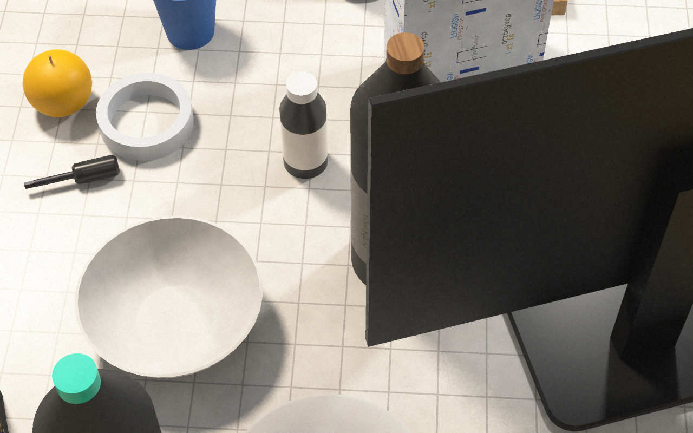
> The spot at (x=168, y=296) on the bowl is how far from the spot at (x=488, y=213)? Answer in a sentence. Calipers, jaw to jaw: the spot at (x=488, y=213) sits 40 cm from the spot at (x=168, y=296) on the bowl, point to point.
Going straight from the spot at (x=168, y=296) on the bowl to the spot at (x=488, y=213) covers 40 cm.
